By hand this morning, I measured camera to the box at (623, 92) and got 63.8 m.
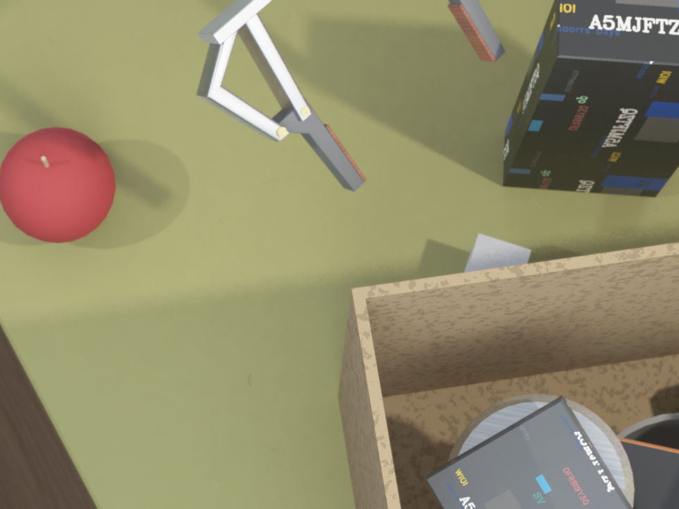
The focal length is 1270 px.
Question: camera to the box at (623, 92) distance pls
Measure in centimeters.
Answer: It looks closer to 63.8 centimeters, so I'd double-check that 63.8 m.

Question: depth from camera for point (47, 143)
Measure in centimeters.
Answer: about 70.7 centimeters

